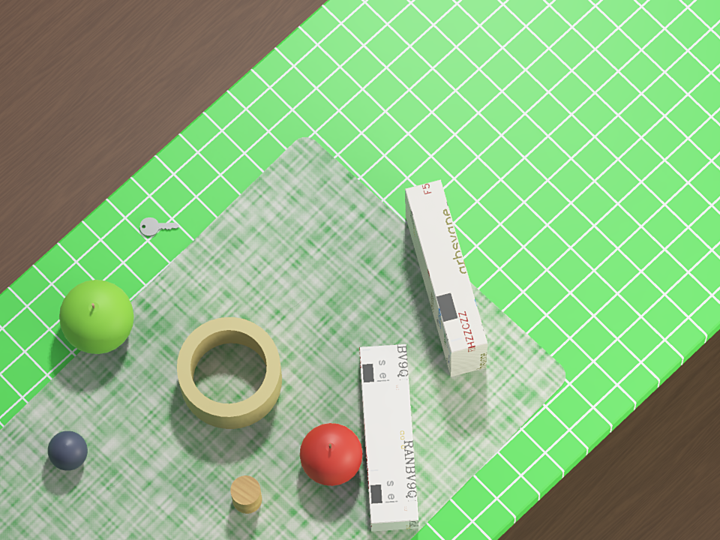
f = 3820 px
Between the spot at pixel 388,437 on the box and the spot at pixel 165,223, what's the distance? A straight line from the spot at pixel 388,437 on the box to the spot at pixel 165,223 would be 0.33 m long.
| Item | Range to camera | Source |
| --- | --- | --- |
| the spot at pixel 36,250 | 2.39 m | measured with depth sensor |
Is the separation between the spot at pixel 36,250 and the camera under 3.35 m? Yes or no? Yes.
